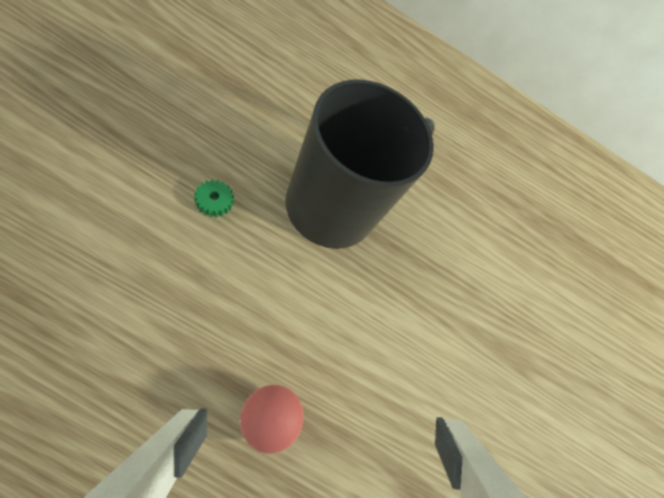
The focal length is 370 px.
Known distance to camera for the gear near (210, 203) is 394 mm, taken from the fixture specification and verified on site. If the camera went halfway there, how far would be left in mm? 197
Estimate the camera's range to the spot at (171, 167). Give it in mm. 411
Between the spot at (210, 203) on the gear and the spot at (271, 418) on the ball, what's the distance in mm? 223
